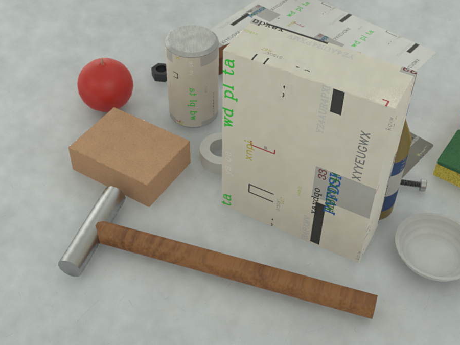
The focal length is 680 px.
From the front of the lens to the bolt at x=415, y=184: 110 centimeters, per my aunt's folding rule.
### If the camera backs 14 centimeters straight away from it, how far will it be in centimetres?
That would be 124 centimeters.

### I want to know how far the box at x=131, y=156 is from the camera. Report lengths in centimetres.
106.8 centimeters.

